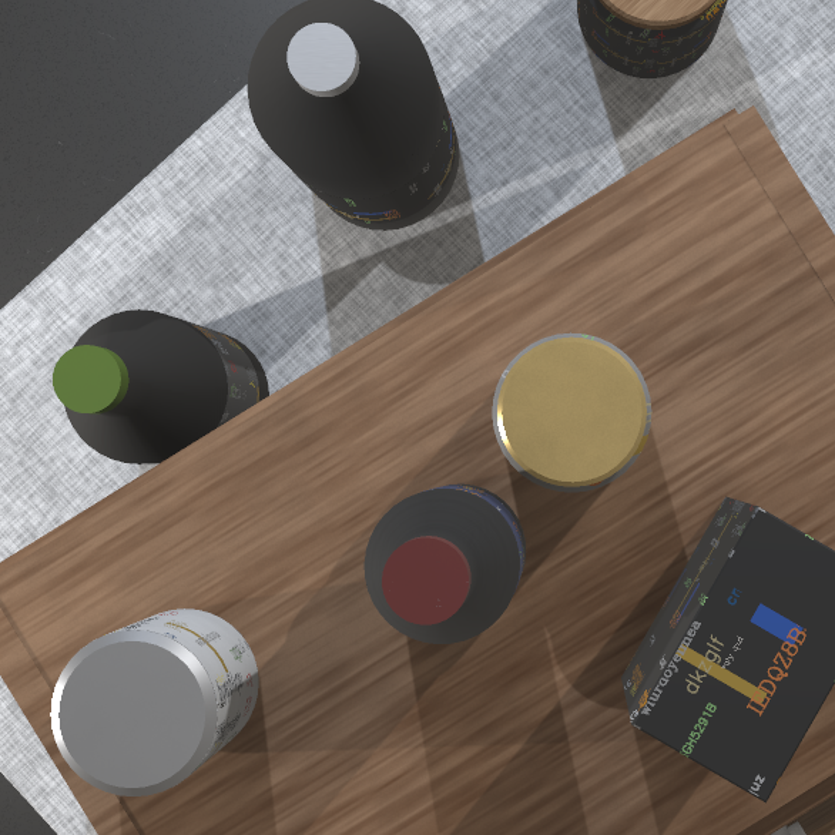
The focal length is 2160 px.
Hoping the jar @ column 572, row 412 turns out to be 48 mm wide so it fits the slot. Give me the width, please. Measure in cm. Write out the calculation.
Depth ≈ 88.3 cm
Opposite edges: (492, 413), (650, 413)
Size in the image = 650 − 492 = 158 px
True size = depth × size in the image / focal length = 88.3 × 158 / 2160 = 6.5 cm
